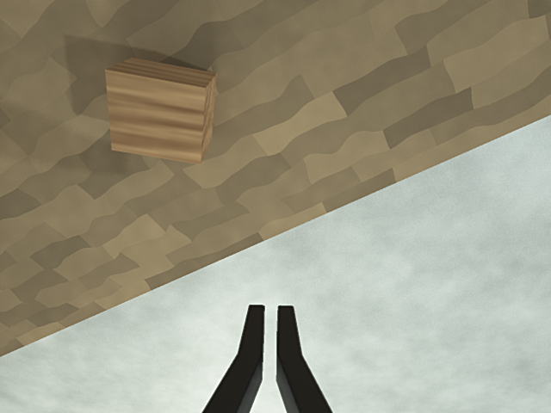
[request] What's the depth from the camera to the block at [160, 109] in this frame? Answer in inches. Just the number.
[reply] 6
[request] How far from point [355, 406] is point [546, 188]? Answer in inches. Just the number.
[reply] 10.2
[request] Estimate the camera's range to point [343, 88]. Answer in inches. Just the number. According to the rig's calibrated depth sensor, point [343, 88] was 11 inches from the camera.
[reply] 11
